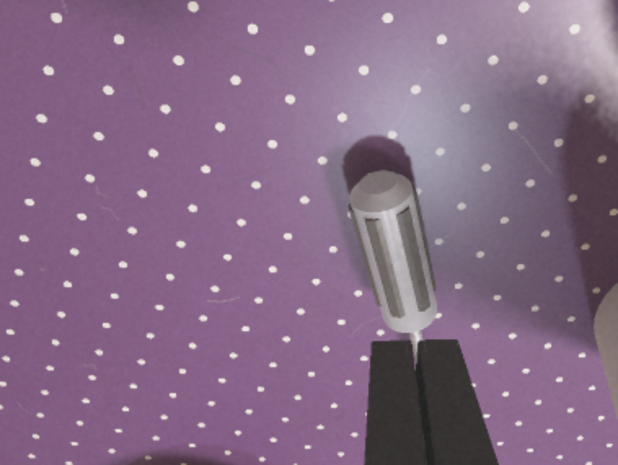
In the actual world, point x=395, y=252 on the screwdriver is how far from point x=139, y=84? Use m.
0.071
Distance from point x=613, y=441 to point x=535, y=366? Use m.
0.057
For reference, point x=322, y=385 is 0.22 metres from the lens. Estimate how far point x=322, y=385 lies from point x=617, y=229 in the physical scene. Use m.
0.104
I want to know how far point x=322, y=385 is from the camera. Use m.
0.22
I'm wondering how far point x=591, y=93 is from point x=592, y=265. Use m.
0.056
